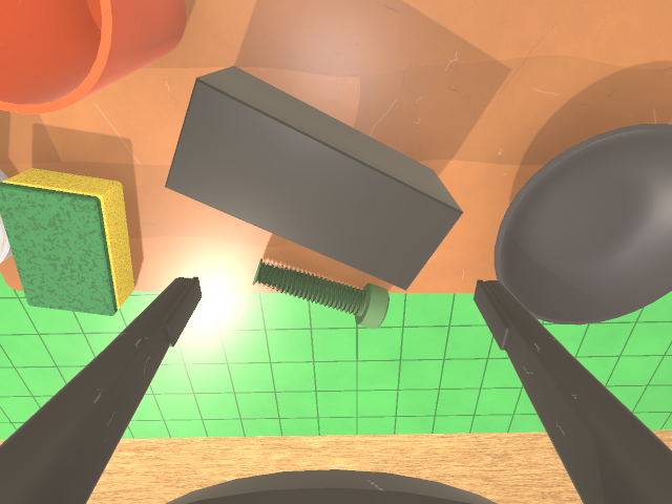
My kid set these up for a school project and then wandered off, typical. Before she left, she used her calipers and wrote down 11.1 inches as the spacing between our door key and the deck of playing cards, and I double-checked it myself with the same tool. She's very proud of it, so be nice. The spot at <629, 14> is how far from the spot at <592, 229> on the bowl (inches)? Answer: around 4.9 inches
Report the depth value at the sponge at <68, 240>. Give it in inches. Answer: around 9 inches
